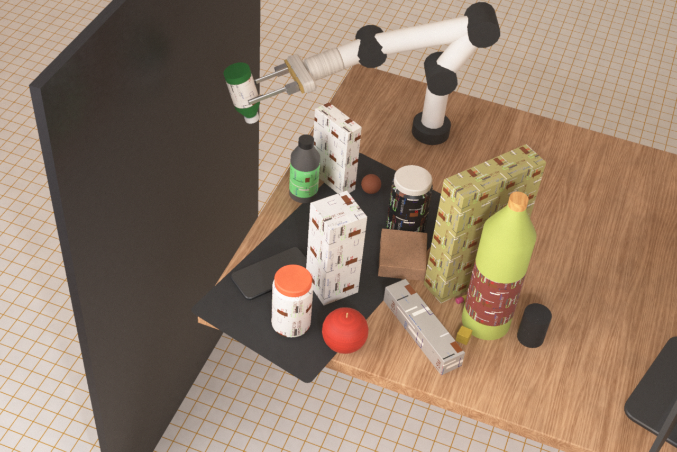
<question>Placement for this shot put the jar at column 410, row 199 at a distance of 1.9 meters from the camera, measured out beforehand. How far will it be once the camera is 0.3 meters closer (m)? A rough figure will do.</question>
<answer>1.6</answer>
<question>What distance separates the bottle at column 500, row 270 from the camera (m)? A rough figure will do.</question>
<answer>1.7</answer>
